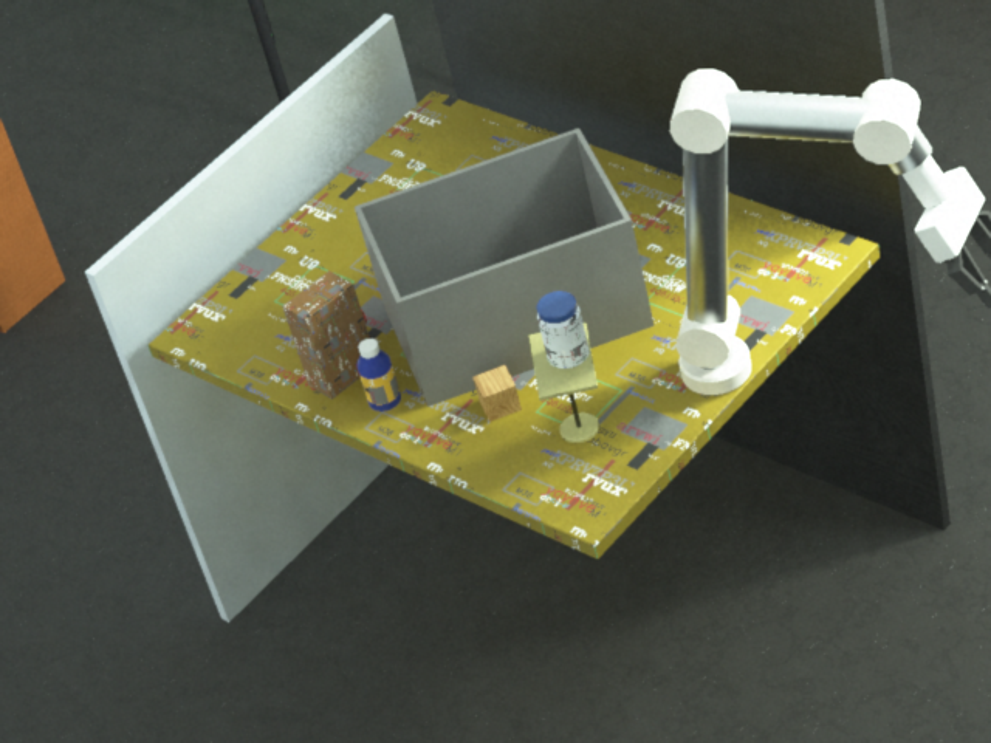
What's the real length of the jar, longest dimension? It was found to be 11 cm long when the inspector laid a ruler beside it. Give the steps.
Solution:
True size = 11.0 cm (from the question)
So the length is 11.0 cm.
